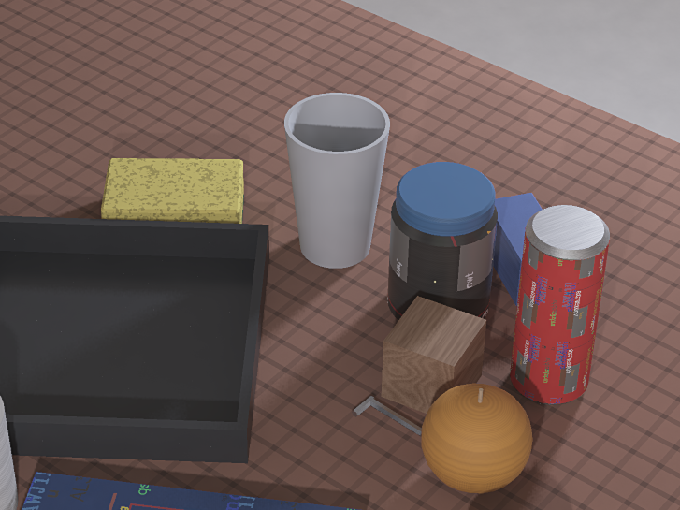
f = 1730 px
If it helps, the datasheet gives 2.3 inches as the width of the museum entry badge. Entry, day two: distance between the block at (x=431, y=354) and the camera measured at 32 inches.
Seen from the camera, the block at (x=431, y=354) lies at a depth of 32 inches.
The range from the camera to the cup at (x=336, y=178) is 34.3 inches.
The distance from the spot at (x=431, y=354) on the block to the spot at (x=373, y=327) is 2.9 inches.
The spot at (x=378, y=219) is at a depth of 37.4 inches.
